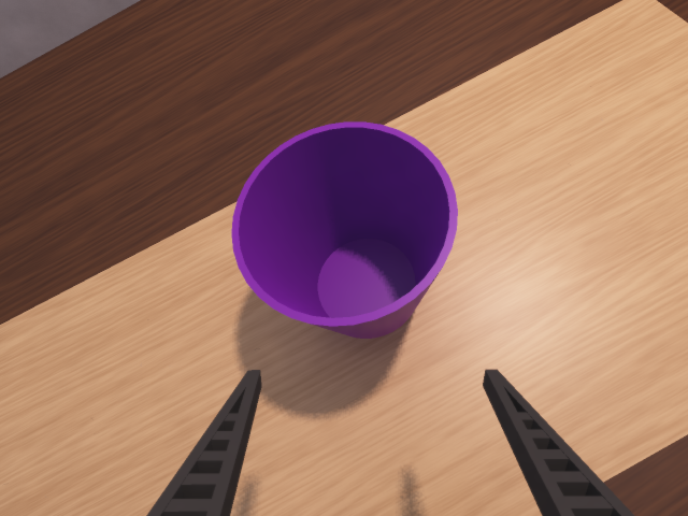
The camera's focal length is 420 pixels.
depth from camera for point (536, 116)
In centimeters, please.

26.9 centimeters.

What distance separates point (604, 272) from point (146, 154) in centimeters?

31.7 centimeters.

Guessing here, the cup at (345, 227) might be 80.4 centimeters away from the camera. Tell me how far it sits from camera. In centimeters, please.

24 centimeters.

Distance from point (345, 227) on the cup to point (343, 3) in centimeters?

21.7 centimeters.

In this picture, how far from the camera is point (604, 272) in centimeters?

22.5 centimeters.

